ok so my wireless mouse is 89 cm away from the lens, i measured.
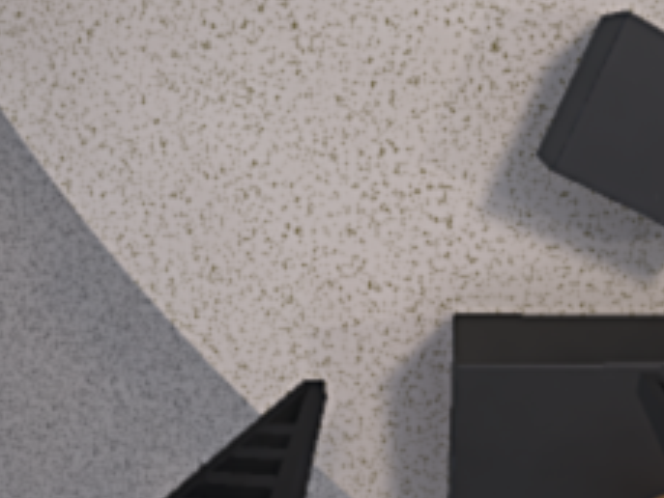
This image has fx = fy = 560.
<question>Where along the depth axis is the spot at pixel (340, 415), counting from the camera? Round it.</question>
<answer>27 cm.</answer>
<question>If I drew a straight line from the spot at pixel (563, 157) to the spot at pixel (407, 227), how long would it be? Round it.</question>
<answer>7 cm.</answer>
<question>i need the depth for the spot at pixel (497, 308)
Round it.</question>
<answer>23 cm.</answer>
